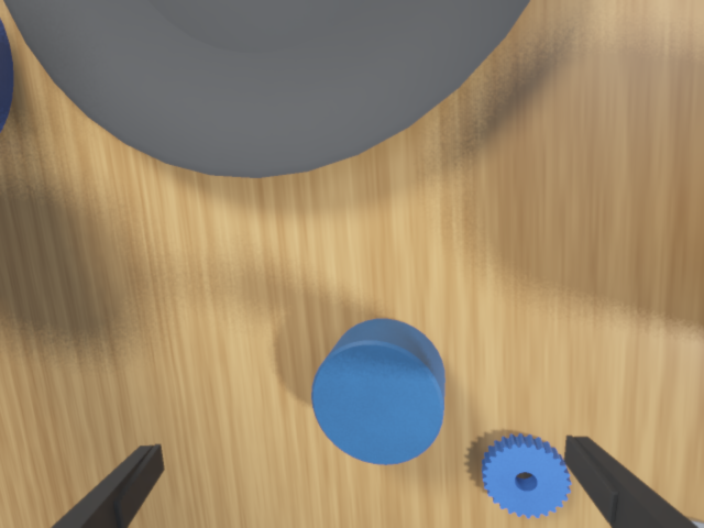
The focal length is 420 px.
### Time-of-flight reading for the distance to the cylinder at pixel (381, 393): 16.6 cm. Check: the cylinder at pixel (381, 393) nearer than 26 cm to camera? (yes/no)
yes

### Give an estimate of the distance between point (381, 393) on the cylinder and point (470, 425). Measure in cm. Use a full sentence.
As the crow flies, point (381, 393) on the cylinder to point (470, 425) is 5.5 cm.

